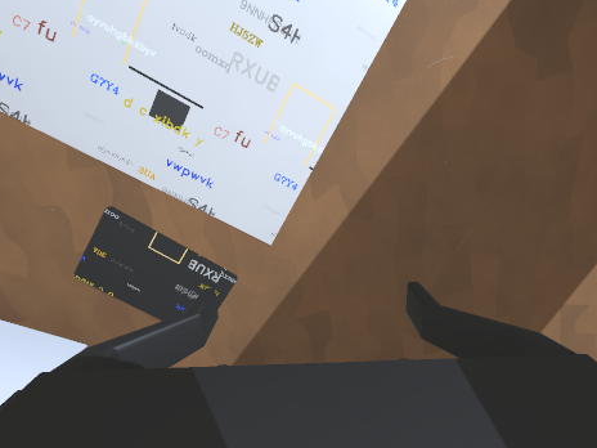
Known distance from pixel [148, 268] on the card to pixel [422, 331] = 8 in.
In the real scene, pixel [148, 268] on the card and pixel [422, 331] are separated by 8 in, point to point.
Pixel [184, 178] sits 9 in from the camera.
